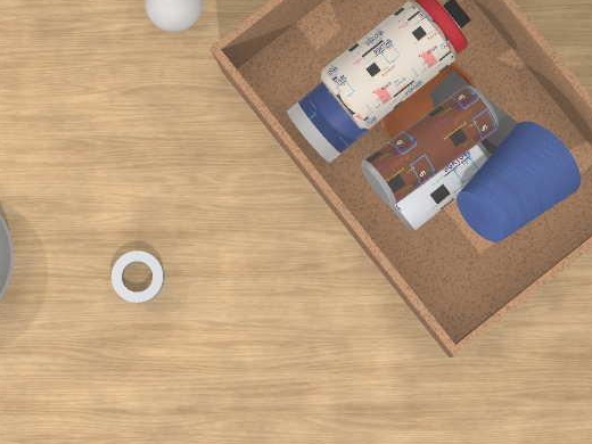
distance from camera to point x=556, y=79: 2.2 m
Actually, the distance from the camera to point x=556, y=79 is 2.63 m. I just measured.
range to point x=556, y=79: 2.63 m
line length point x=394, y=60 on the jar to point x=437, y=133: 0.1 m
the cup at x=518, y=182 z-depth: 2.56 m
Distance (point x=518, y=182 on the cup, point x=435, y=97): 0.19 m
